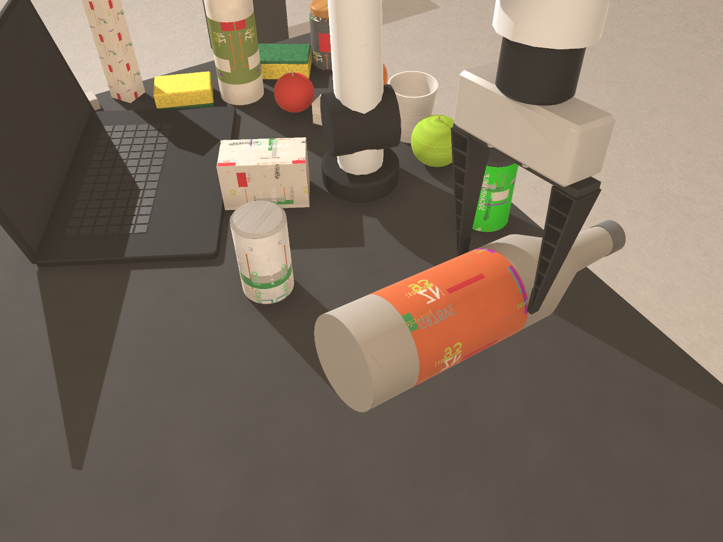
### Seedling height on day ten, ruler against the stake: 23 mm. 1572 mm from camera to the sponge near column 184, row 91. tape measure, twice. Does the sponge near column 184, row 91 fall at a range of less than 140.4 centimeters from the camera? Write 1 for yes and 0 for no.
0

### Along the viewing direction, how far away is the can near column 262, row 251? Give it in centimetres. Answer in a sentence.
Along the camera's viewing axis, the can near column 262, row 251 is 108.6 centimeters out.

